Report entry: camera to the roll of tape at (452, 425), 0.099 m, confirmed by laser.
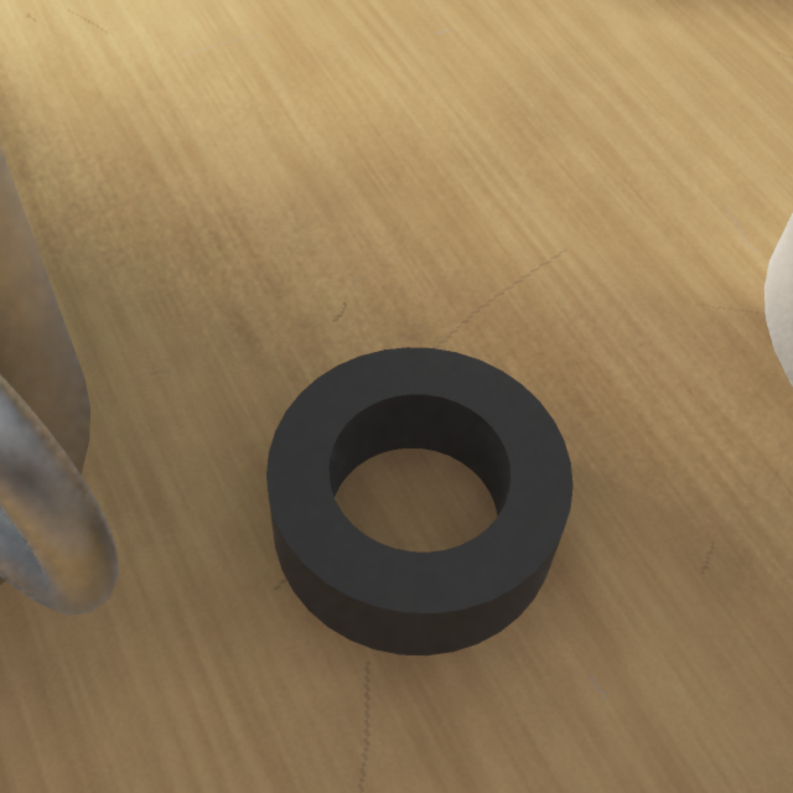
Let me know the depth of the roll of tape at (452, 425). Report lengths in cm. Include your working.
Depth ≈ 9.9 cm (as stated)
So the depth is 9.9 cm.
